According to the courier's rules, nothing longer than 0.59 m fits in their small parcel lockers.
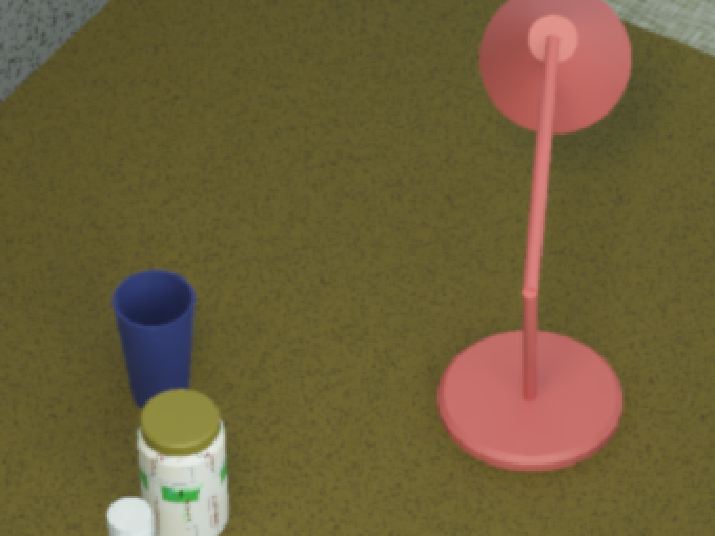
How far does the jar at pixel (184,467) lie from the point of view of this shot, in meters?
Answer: 2.65
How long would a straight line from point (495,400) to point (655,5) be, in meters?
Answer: 1.71
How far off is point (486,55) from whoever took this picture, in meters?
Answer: 2.86
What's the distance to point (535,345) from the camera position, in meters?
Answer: 2.72
